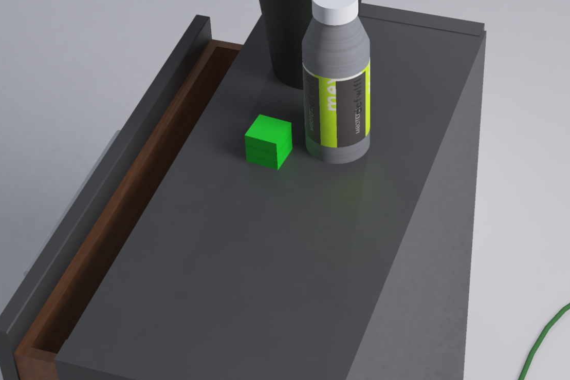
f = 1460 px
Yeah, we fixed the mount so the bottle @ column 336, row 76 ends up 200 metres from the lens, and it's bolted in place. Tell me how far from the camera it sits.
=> It looks closer to 0.957 metres, so I'd double-check that 200 metres.
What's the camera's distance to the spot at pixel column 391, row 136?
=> about 1.028 metres
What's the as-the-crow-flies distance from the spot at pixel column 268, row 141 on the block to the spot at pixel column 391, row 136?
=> about 0.093 metres
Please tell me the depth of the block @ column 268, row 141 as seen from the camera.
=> about 0.993 metres
